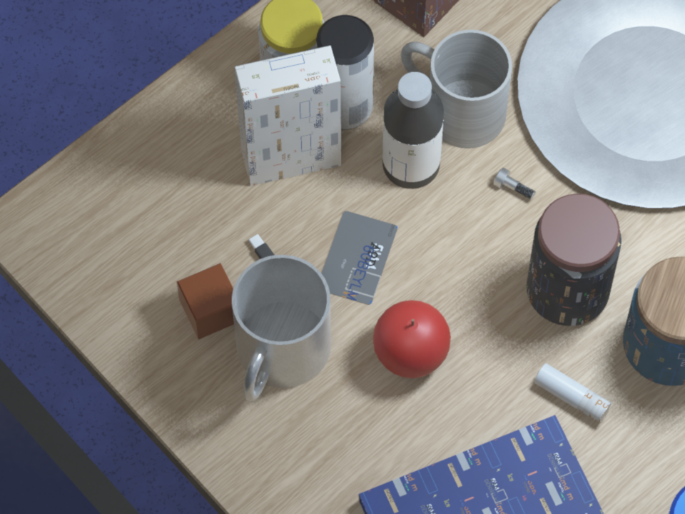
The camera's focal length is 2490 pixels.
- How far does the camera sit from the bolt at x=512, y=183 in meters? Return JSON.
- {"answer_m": 2.35}
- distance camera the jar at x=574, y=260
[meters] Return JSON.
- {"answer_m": 2.19}
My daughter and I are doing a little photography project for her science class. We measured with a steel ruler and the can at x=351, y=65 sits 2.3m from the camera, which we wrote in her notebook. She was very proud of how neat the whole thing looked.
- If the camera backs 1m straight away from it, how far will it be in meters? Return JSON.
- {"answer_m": 3.3}
